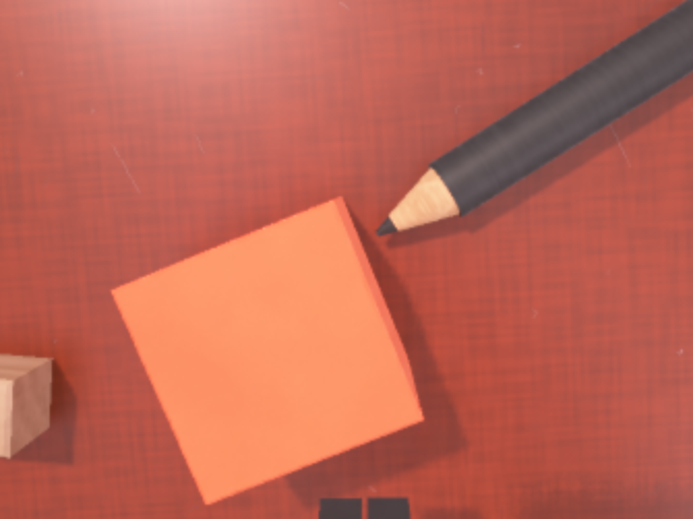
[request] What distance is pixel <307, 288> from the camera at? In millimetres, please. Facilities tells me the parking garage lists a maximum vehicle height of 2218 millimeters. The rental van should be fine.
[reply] Approximately 146 millimeters
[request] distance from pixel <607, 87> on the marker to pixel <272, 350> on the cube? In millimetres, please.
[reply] Approximately 118 millimeters
